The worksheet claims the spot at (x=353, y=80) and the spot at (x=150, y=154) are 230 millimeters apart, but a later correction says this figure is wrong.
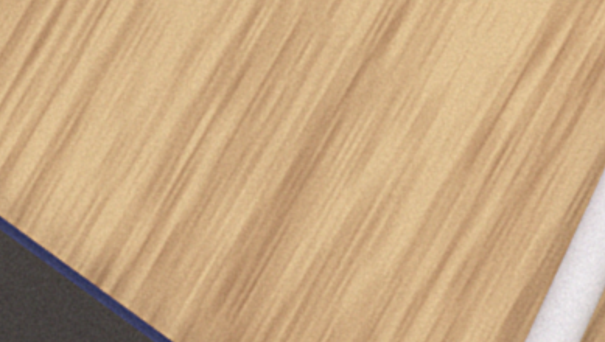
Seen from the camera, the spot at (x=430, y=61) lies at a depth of 905 millimeters.
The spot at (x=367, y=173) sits 902 millimeters from the camera.
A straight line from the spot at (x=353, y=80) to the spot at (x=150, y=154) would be 37 millimeters long.
